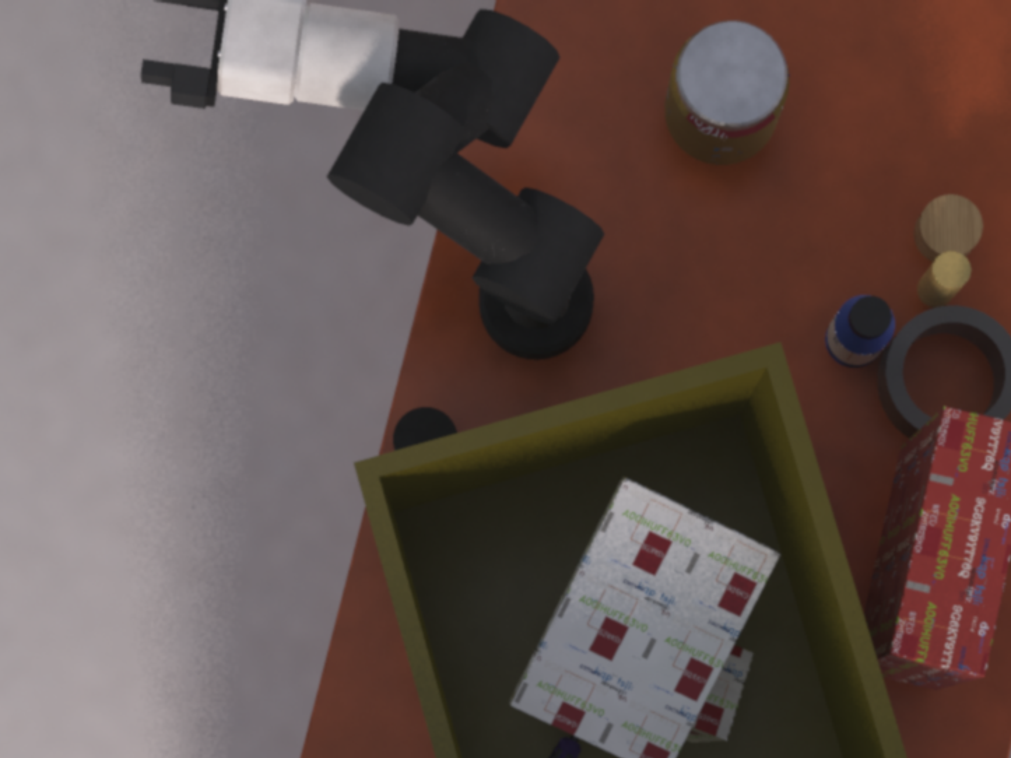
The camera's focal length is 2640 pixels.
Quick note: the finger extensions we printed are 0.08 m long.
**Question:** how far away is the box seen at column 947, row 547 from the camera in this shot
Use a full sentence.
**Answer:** The camera depth at the box seen at column 947, row 547 is 1.78 m.

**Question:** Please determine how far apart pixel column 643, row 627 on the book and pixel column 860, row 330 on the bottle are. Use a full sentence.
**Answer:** The Euclidean distance from pixel column 643, row 627 on the book to pixel column 860, row 330 on the bottle measures 0.27 m.

